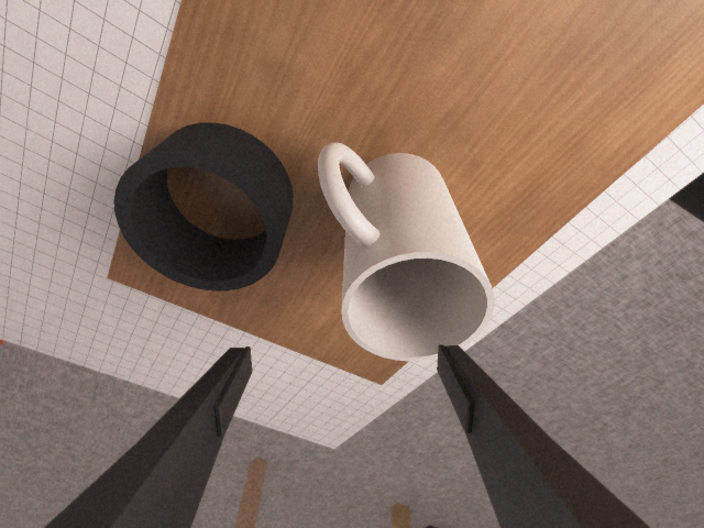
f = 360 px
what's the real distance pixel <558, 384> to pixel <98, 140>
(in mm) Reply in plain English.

My estimate is 1823 mm.

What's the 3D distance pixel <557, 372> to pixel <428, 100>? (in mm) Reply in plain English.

~1651 mm

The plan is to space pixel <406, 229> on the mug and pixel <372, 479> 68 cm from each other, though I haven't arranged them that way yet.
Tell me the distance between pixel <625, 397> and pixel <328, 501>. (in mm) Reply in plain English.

1854 mm

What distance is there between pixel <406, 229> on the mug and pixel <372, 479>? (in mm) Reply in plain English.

Roughly 2412 mm in a straight line.

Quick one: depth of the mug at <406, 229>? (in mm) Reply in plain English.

Depth: 156 mm.

